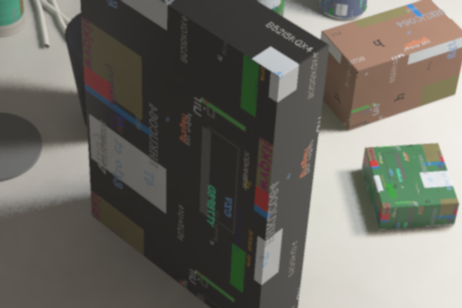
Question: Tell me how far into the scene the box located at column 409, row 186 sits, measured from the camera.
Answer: about 46.9 inches

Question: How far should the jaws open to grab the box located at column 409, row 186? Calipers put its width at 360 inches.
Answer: That 360 inches doesn't fit this picture. I'd estimate 3.1 inches.

